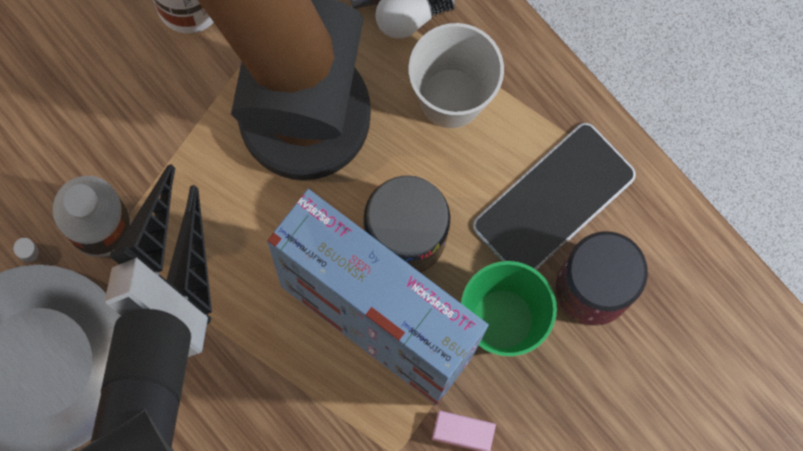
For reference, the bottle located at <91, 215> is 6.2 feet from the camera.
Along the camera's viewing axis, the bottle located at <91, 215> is 6.2 feet out.
